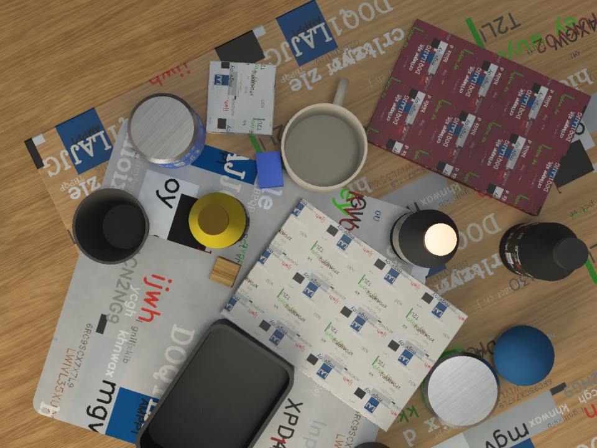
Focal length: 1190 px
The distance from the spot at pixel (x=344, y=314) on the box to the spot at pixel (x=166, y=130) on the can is 275 mm.
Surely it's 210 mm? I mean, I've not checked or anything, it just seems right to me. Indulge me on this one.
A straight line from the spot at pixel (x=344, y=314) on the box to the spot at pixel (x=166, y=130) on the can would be 275 mm long.
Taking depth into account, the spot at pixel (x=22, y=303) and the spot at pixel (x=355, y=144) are 874 mm apart.
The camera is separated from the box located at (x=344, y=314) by 1287 mm.
